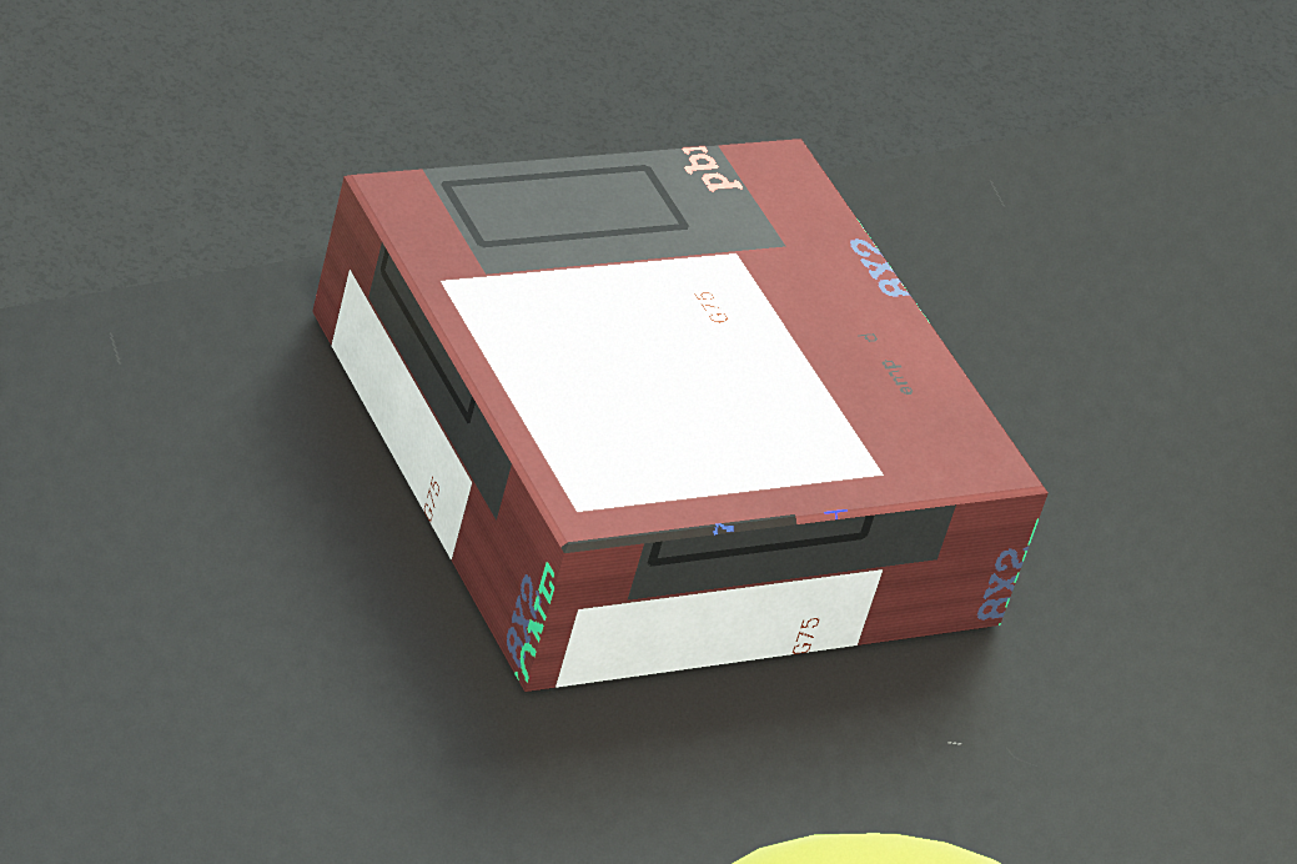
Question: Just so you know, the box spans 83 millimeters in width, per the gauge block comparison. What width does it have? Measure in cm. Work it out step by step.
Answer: Real span: about 8.3 cm (given)
There's nothing to calculate: the width is 8.3 cm.
